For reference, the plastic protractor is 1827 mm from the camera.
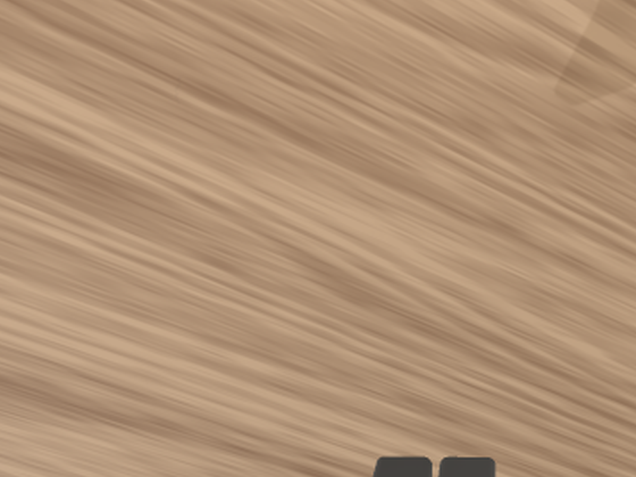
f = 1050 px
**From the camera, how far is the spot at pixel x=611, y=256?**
approx. 153 mm

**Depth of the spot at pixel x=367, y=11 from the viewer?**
approx. 129 mm

